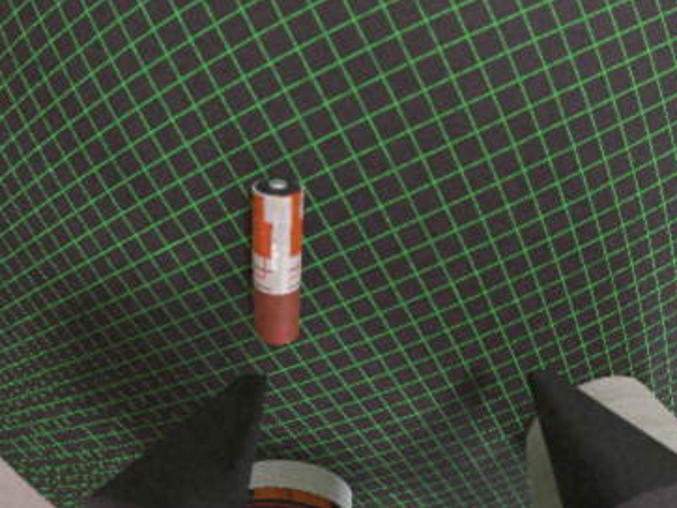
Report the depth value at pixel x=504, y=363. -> 17 centimetres
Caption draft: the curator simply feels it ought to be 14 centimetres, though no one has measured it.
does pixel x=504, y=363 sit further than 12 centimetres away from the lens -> Yes
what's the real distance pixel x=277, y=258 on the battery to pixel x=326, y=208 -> 2 centimetres
